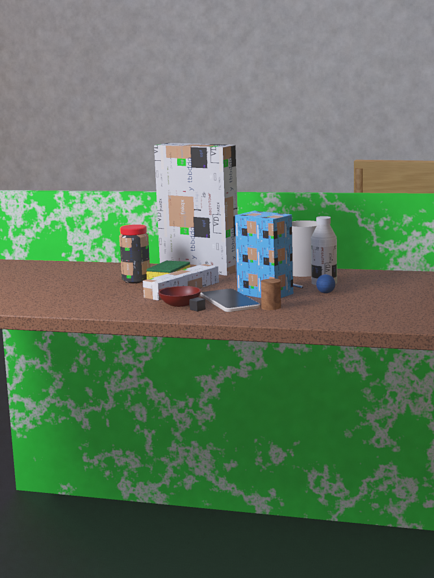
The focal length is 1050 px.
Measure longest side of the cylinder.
~0.06 m
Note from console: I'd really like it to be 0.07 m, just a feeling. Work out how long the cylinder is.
~0.06 m
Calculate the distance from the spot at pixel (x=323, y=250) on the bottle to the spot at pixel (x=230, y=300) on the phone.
~0.25 m
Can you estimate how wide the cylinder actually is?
~0.04 m
